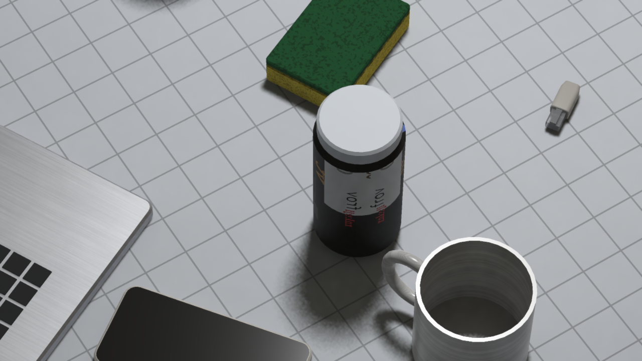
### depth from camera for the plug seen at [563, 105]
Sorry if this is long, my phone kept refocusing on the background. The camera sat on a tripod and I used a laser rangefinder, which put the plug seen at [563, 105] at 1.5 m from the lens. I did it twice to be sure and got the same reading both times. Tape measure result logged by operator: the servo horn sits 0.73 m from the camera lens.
1.5 m

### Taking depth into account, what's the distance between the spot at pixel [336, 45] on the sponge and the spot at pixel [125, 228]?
0.19 m

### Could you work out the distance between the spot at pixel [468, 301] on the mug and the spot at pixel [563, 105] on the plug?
0.15 m

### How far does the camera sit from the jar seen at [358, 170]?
1.36 m

